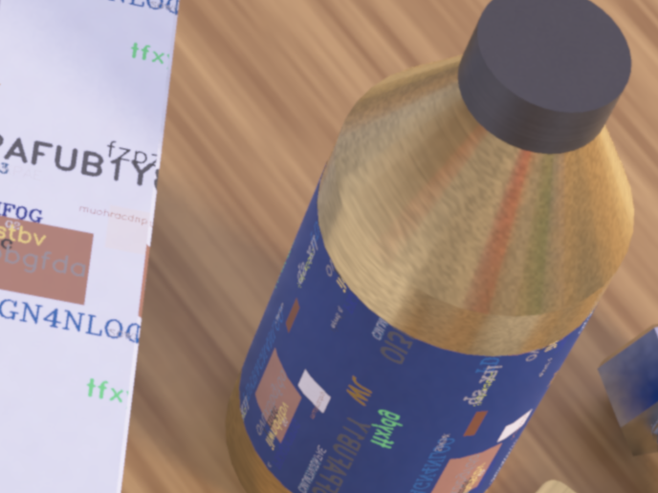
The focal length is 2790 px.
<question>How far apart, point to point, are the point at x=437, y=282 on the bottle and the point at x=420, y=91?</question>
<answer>About 0.037 m.</answer>
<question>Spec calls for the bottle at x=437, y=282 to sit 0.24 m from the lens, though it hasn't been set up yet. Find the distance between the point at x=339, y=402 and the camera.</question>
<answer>About 0.573 m from the camera.</answer>
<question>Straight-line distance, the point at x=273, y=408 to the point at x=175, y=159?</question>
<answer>It's about 0.095 m.</answer>
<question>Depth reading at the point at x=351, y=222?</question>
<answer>The point at x=351, y=222 sits about 0.54 m away.</answer>
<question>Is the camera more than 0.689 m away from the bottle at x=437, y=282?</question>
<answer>nope</answer>
